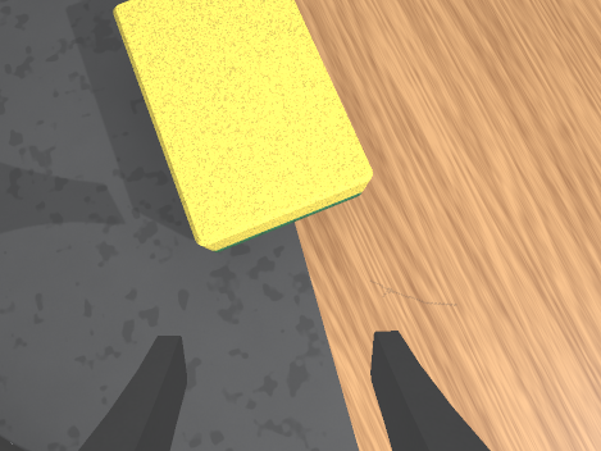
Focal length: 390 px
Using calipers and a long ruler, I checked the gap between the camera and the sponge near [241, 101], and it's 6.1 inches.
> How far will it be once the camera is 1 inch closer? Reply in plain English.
That would be 5.1 inches.
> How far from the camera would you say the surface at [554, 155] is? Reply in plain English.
7.2 inches from the camera.
